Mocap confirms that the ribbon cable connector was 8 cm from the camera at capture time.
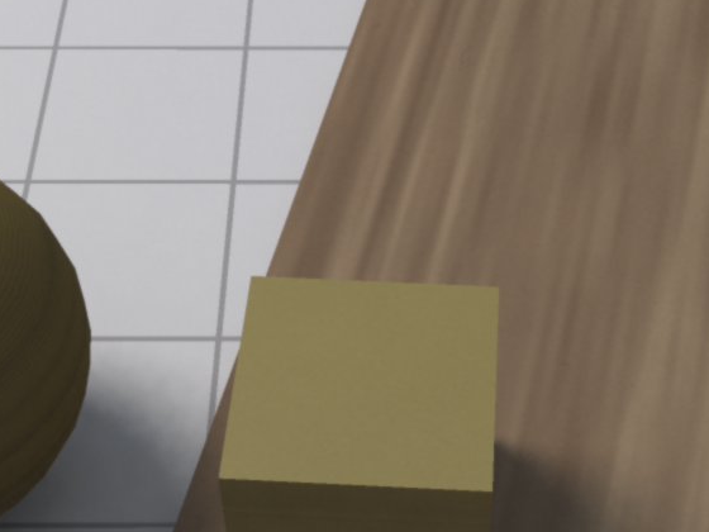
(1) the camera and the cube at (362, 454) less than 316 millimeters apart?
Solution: yes
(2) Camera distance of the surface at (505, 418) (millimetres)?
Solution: 260 millimeters
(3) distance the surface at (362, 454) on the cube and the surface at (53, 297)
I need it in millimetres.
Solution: 48 millimeters
